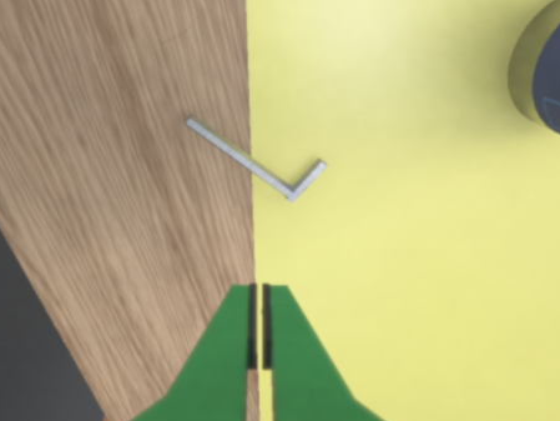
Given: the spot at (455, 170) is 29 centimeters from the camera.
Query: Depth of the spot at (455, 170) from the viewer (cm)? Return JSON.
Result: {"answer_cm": 29}
